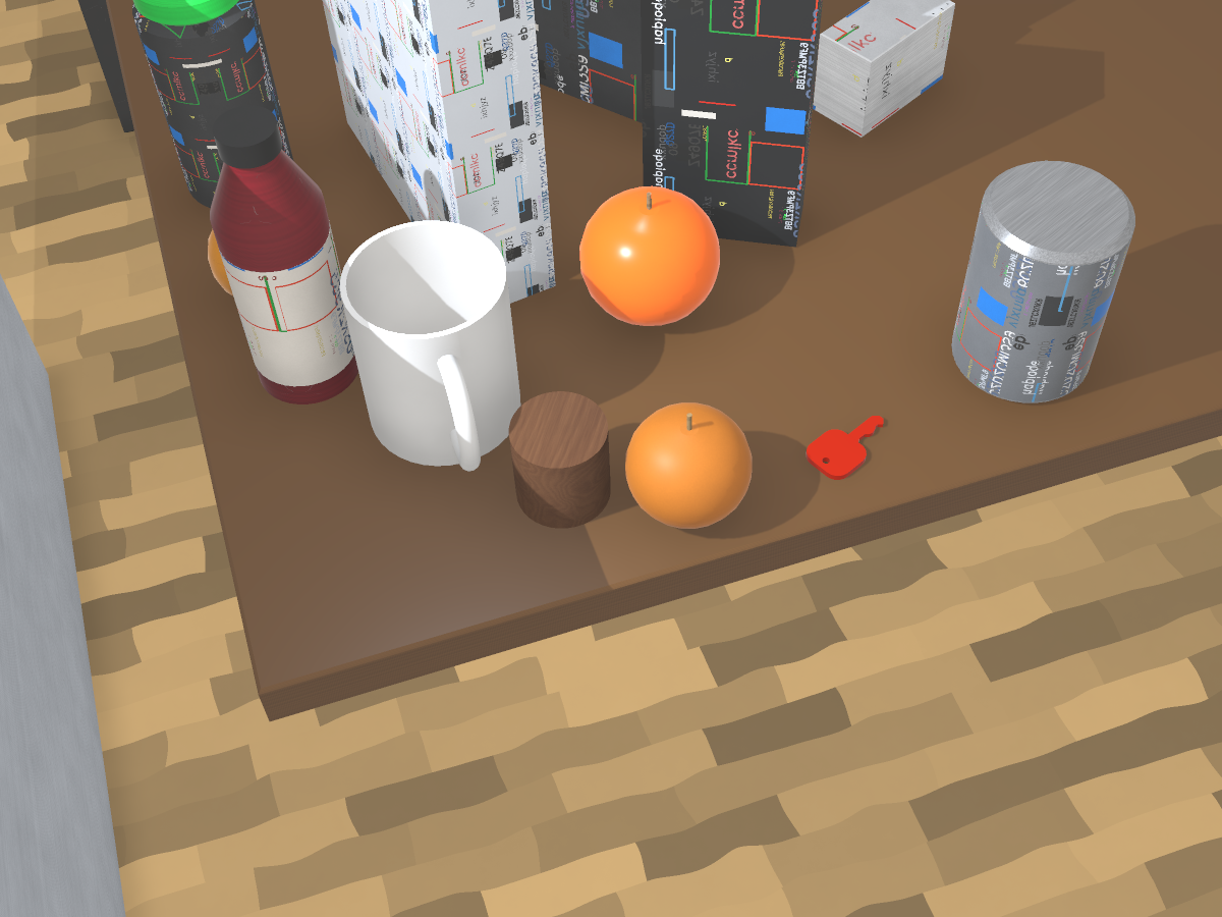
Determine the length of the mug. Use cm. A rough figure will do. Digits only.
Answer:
13
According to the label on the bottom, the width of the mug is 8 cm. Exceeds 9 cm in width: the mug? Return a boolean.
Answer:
False
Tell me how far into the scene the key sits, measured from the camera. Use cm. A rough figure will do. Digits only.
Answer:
81
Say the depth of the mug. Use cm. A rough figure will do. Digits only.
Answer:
76
